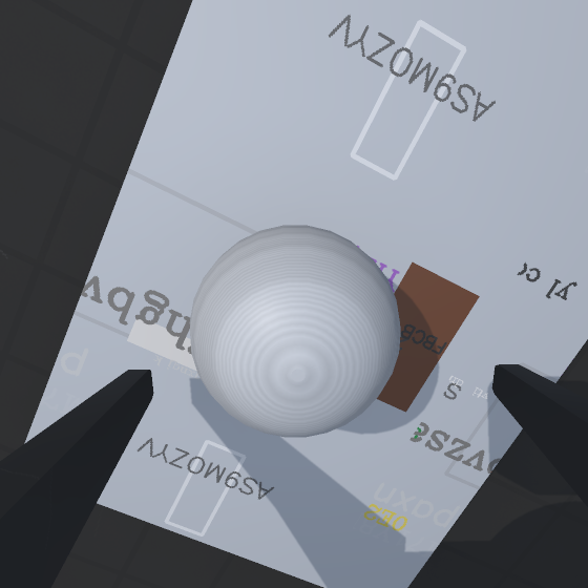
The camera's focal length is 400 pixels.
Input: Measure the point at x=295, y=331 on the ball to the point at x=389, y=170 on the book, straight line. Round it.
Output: 7 centimeters.
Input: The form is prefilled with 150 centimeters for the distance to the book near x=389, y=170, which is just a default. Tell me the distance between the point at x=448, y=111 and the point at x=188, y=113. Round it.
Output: 8 centimeters.
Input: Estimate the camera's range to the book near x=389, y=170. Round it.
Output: 13 centimeters.
